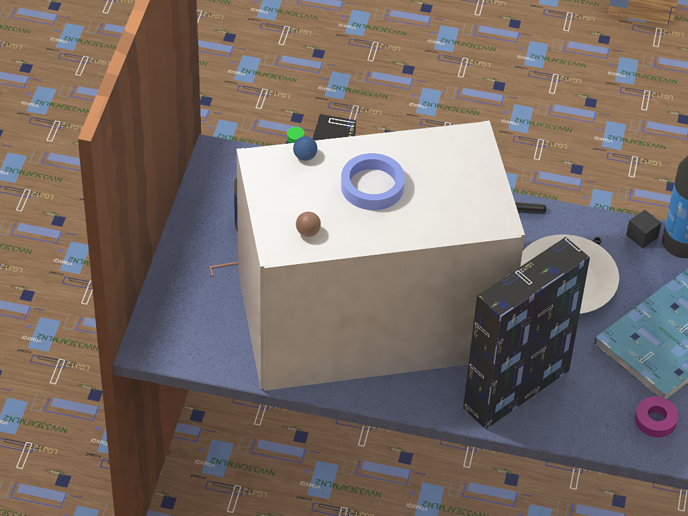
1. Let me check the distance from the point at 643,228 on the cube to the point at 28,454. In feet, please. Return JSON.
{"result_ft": 4.3}
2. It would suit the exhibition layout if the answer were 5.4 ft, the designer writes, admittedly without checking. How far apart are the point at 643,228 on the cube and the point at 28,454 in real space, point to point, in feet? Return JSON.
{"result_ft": 4.3}
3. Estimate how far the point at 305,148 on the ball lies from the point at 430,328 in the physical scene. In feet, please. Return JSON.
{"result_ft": 1.2}
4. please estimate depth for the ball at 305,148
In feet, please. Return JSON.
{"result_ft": 11.2}
